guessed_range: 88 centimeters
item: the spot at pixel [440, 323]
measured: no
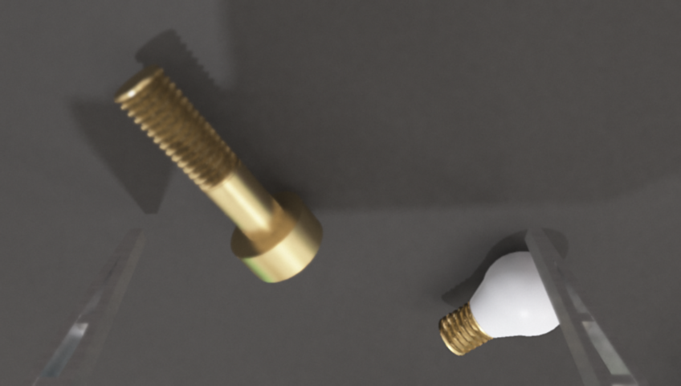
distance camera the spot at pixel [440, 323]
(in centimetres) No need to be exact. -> Approximately 16 centimeters
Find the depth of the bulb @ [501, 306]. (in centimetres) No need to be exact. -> Approximately 14 centimeters
